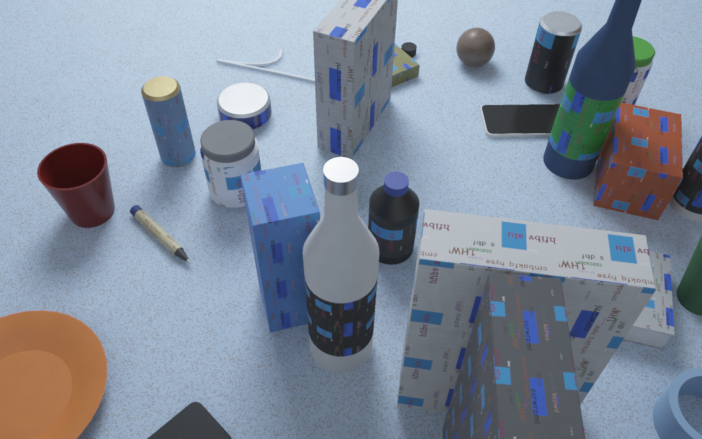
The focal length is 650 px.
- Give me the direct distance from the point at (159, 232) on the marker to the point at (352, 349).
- ~0.327 m
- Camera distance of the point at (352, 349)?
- ~0.725 m
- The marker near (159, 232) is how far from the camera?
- ~0.877 m
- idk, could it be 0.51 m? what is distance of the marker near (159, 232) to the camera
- ~0.877 m
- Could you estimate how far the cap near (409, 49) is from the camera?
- ~1.153 m
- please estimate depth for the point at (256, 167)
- ~0.894 m
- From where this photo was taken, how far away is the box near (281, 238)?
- ~0.666 m
